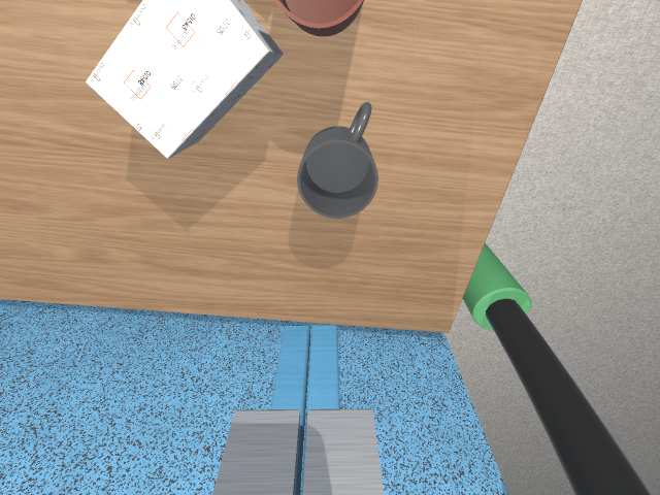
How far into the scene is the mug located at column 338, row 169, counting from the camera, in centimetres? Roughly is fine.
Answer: 39 cm
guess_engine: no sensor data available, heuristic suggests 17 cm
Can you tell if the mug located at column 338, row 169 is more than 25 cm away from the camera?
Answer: yes
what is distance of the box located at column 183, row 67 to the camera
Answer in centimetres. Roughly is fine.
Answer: 27 cm
